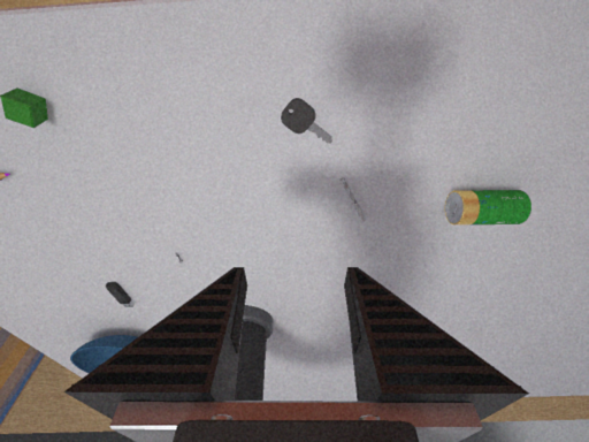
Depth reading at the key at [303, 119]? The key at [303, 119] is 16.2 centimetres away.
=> 16.2 centimetres.
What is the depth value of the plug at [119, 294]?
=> 27.3 centimetres.
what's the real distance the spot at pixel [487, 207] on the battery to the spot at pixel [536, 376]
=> 46.2 centimetres.
